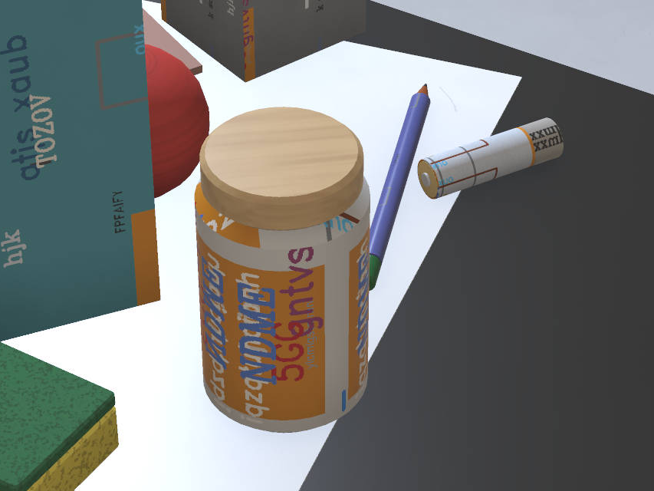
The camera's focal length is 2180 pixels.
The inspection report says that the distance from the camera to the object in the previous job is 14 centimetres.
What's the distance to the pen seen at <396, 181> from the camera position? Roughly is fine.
95 centimetres

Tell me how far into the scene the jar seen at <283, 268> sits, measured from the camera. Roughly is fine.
78 centimetres

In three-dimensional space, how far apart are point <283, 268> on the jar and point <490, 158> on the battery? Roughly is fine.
20 centimetres

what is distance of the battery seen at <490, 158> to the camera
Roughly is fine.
95 centimetres

